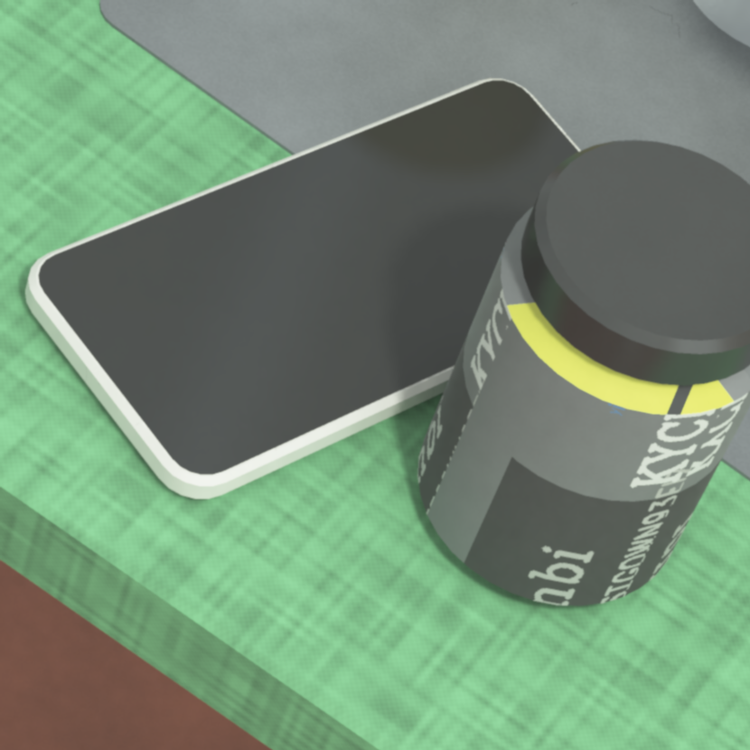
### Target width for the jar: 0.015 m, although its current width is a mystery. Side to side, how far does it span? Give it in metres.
0.062 m.

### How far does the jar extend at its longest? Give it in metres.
0.11 m.

